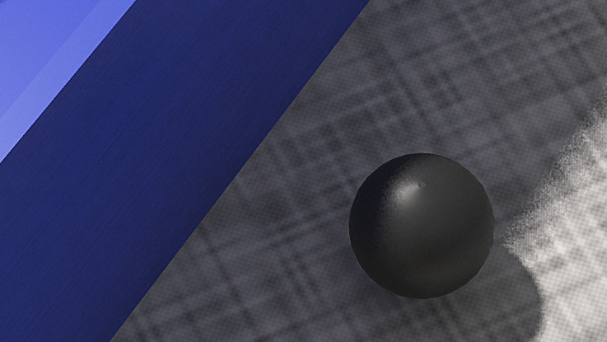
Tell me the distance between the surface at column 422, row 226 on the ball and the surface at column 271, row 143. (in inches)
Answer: 3.2
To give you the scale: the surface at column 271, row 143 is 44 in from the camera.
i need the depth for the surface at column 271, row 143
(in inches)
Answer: 44
